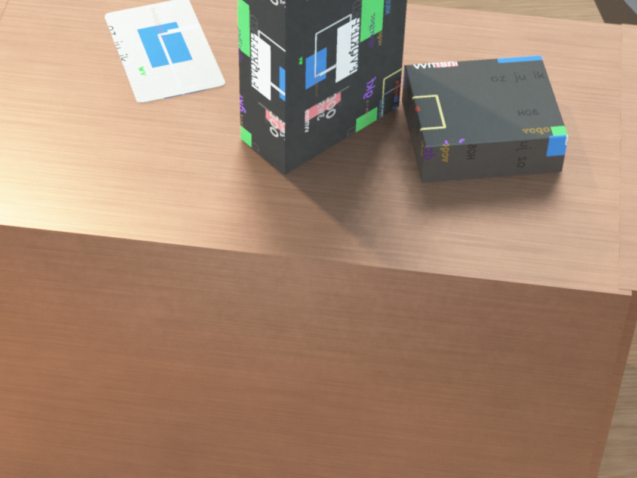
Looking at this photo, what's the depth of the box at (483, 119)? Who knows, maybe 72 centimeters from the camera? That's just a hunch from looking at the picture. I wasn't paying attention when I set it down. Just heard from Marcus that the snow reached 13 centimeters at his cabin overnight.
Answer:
about 90.2 centimeters
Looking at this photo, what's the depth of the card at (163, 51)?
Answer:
about 97.9 centimeters
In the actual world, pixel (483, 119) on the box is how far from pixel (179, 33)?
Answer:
about 20.7 centimeters
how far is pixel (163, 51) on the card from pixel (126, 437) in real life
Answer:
about 24.2 centimeters
